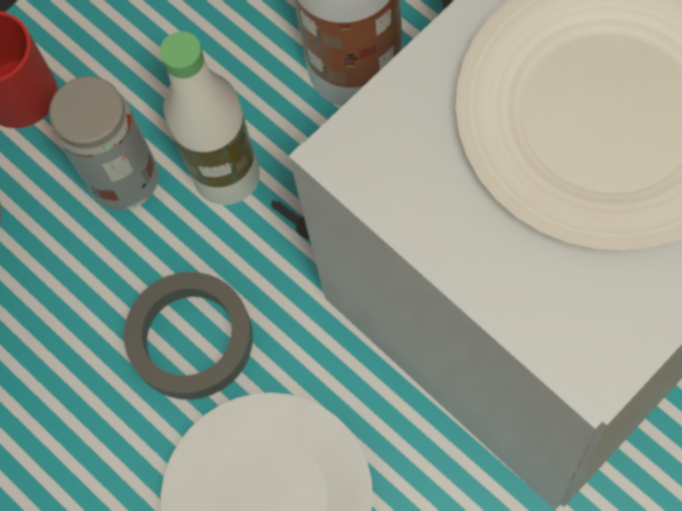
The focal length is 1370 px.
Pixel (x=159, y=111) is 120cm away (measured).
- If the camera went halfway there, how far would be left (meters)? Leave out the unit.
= 0.6
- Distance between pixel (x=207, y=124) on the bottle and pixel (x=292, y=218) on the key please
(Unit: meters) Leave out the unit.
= 0.154
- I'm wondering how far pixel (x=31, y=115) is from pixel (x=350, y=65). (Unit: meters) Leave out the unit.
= 0.287
